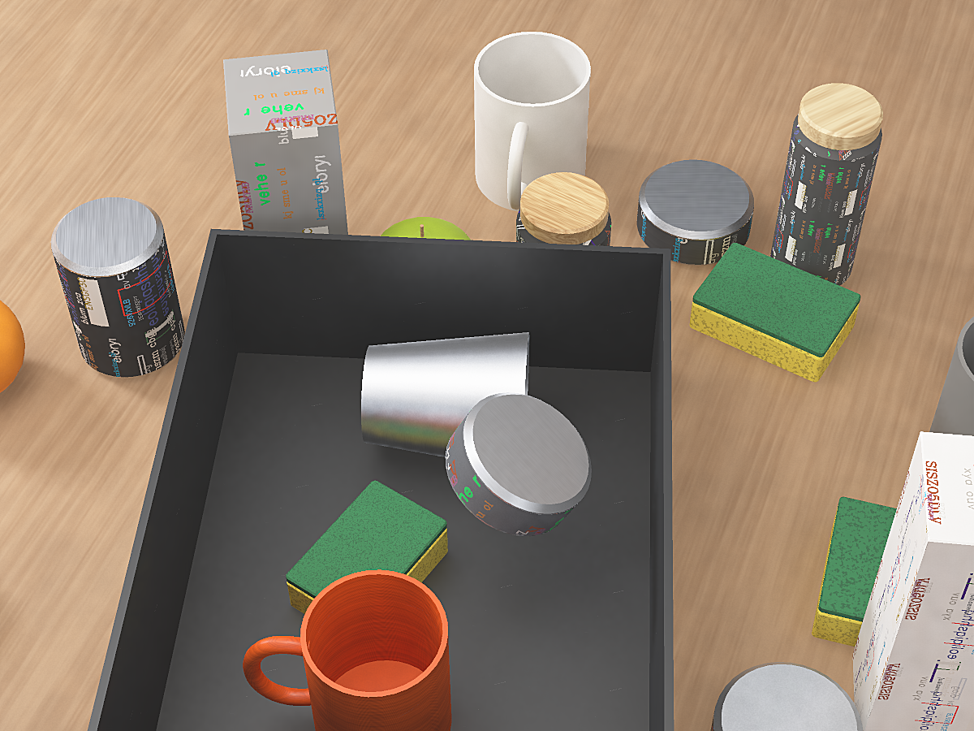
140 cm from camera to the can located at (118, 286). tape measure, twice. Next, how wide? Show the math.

Depth = 140.0 cm (given)
Edges: (66, 298), (173, 275)
Apparent span = √((173 − 66)² + (298 − 275)²) = 109 px
Focal length ≈ 1690 px
Real span = depth × apparent span / focal length = 140.0 × 109 / 1690 = 9.0 cm
